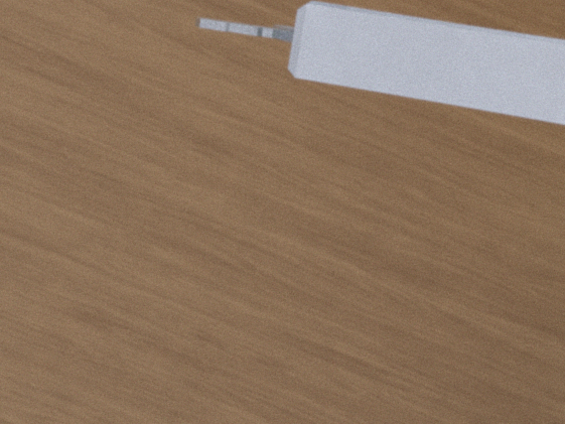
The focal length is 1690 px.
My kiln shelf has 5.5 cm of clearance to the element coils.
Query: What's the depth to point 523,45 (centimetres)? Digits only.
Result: 33.7
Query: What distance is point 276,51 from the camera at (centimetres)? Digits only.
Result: 191.2
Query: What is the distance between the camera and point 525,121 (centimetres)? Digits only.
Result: 194.9
